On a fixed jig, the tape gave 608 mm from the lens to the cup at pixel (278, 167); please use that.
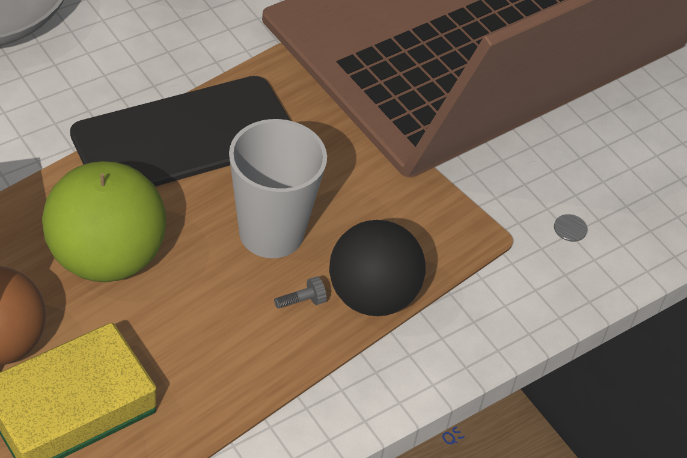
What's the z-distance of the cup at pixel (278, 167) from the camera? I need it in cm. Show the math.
Depth ≈ 60.8 cm (from the question)
Answer: 60.8 cm
